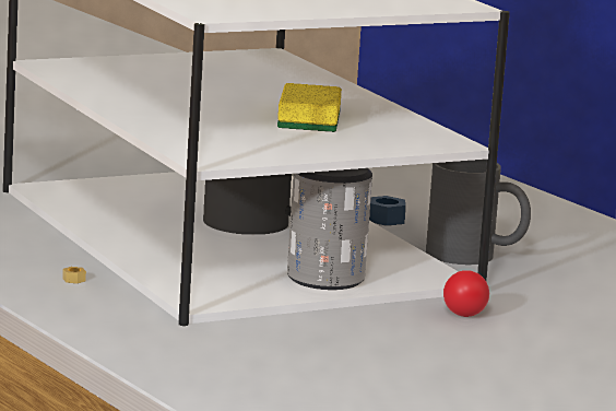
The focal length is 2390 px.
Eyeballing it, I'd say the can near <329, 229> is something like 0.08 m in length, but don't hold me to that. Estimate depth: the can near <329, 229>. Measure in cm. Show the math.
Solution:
Physical size ≈ 11.3 cm
Endpoints: (325, 289), (333, 170)
Size in pixels = √((333 - 325)² + (289 - 170)²) = 119 px
Distance = focal length × physical size / size in pixels = 2390 × 11.3 / 119 = 226.9 cm
